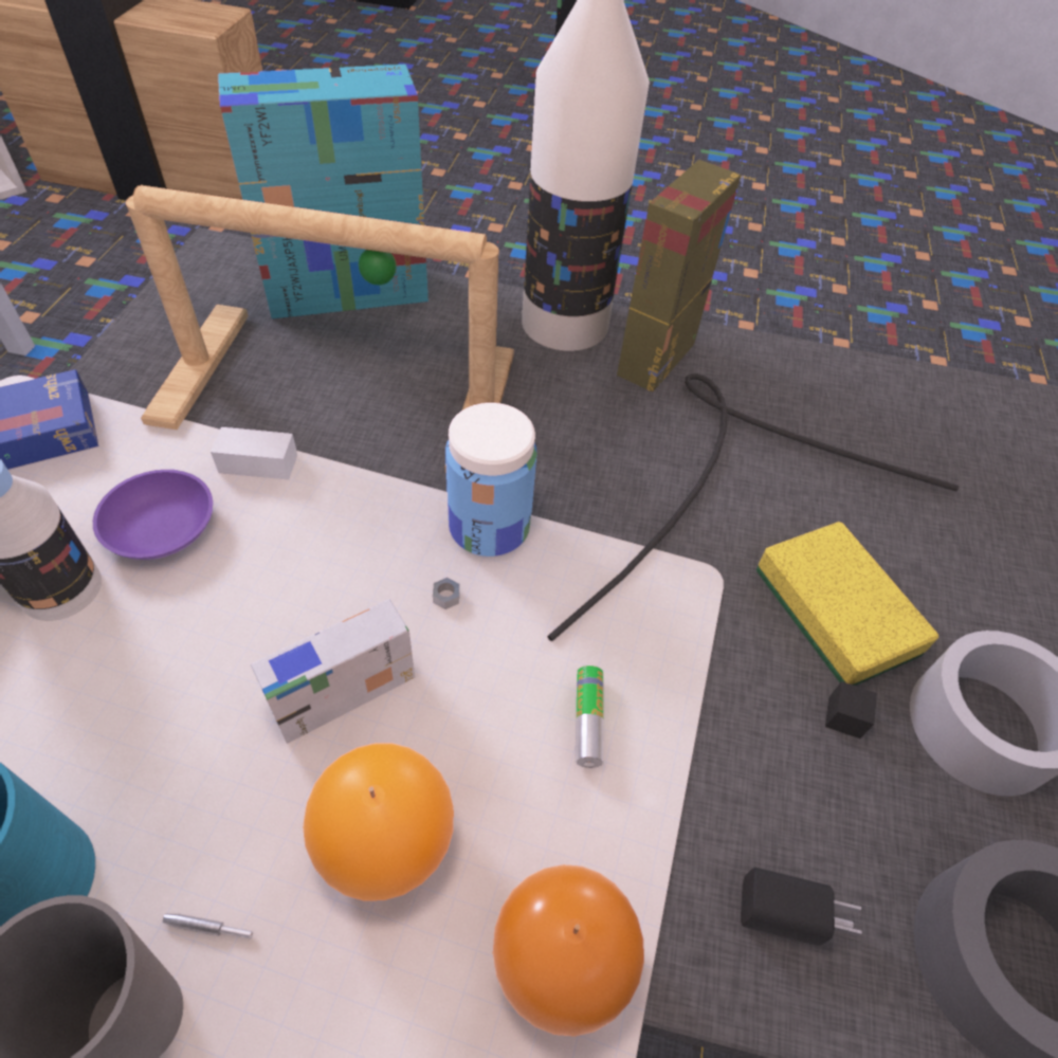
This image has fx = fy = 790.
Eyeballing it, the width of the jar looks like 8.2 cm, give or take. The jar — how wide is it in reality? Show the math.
Distance ≈ 55.3 cm
Edge pixels: (447, 479), (533, 479)
Span in the image = 533 − 447 = 86 px
Actual span = distance × span in the image ÷ focal length = 55.3 × 86 ÷ 790 = 6.0 cm
